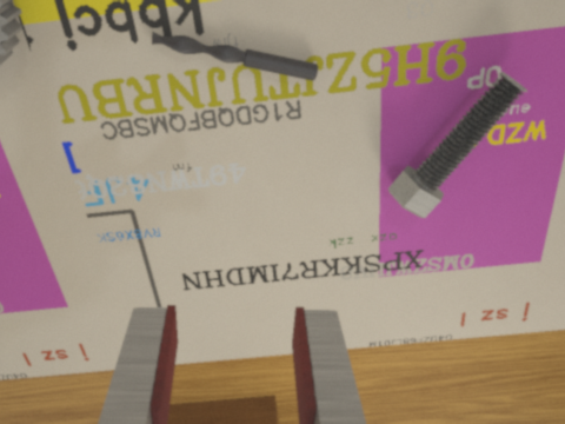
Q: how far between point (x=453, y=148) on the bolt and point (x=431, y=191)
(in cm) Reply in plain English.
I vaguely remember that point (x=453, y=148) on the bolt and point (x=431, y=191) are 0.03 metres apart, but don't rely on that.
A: Estimated: 2.5cm.
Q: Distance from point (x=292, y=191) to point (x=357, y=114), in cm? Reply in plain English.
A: 5.7cm
